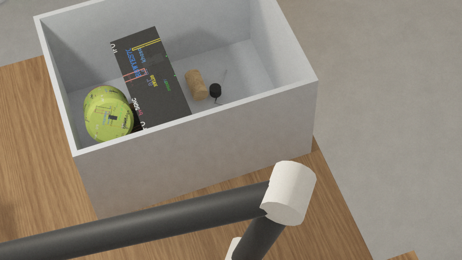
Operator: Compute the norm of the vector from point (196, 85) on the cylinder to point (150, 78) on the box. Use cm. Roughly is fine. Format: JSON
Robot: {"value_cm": 20}
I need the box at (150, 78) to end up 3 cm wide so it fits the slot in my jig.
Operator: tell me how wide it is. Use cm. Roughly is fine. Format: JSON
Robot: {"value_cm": 8}
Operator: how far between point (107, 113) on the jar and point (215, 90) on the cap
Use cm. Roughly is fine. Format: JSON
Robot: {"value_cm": 28}
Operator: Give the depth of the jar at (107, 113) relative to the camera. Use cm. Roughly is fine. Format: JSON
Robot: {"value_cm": 121}
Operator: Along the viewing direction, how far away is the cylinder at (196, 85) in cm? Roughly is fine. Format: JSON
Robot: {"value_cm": 143}
